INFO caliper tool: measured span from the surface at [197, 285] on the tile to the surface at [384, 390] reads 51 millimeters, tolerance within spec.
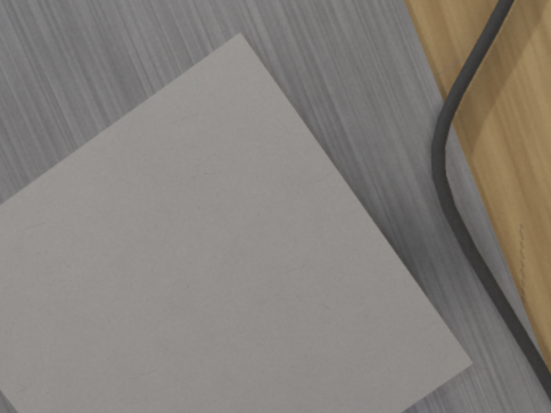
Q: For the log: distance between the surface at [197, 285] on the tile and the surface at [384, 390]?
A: 51 millimeters
